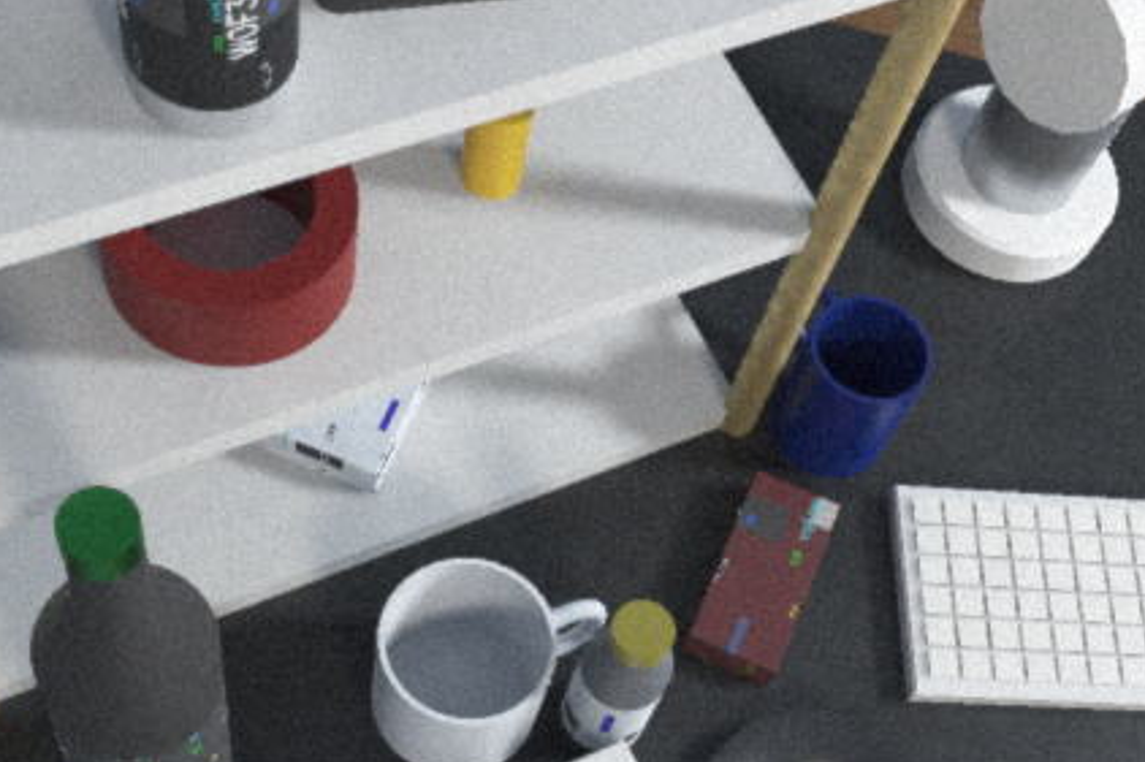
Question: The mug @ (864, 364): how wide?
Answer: 2.6 inches

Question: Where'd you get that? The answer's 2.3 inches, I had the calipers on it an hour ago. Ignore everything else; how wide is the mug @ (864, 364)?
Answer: 2.3 inches

